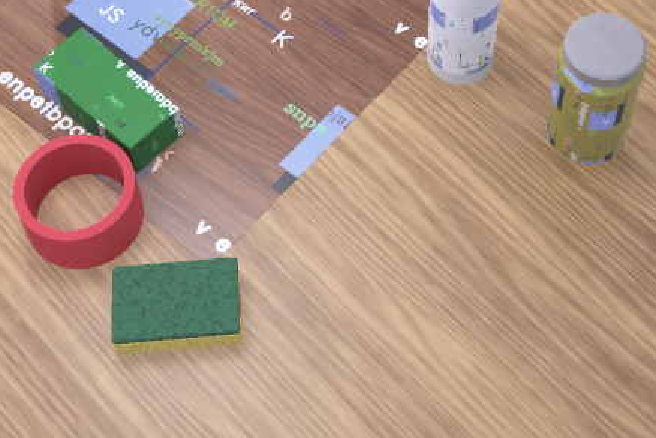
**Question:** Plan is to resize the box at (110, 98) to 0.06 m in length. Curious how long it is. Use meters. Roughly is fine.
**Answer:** 0.12

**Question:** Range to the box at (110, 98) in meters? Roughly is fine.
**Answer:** 1.13

